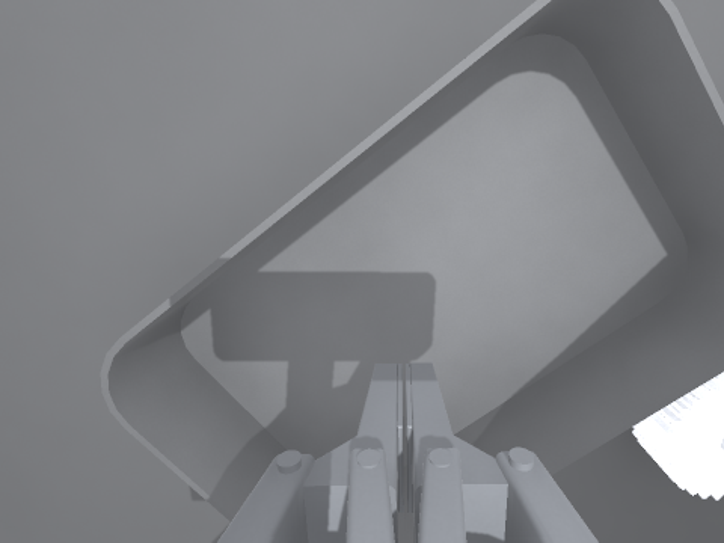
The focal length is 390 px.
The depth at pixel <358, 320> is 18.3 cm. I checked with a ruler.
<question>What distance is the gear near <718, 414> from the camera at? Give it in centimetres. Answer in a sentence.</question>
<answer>Along the camera's viewing axis, the gear near <718, 414> is 15.7 cm out.</answer>
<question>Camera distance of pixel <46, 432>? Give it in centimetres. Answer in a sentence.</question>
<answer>Along the camera's viewing axis, pixel <46, 432> is 21.6 cm out.</answer>
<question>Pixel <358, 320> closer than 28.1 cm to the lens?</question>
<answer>yes</answer>
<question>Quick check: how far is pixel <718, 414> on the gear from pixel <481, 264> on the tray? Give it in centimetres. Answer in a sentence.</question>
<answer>The direct distance between pixel <718, 414> on the gear and pixel <481, 264> on the tray works out to 12.4 cm.</answer>
